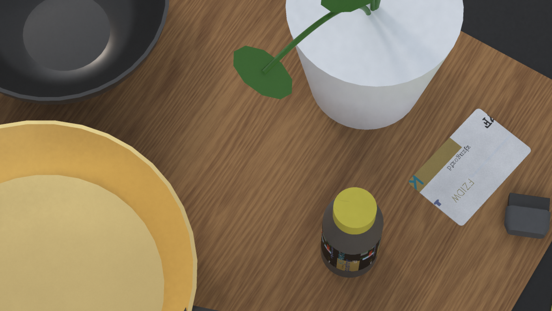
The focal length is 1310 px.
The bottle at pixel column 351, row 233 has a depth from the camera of 35.7 in.
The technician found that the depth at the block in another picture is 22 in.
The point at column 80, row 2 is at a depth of 41.9 in.
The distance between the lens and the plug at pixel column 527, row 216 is 38.6 in.
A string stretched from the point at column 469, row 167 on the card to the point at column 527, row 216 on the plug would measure 2.4 in.
